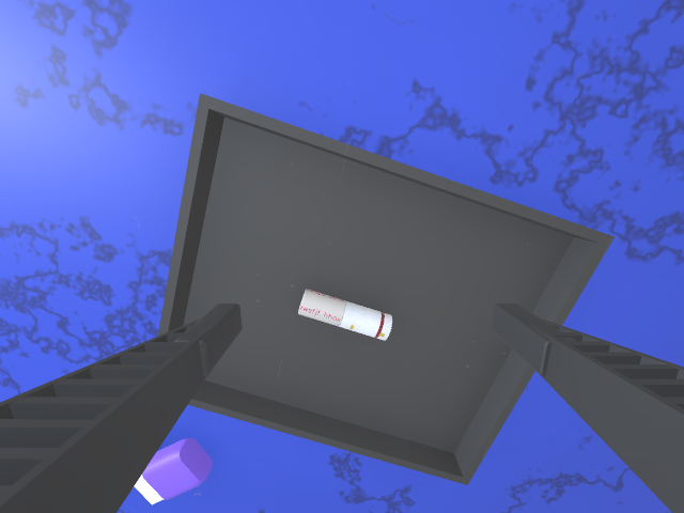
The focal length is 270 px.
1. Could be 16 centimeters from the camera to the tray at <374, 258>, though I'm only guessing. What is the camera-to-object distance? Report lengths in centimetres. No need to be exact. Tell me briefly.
Somewhere near 15 centimeters.
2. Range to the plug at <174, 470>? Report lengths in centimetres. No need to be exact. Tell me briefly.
17 centimeters or so.
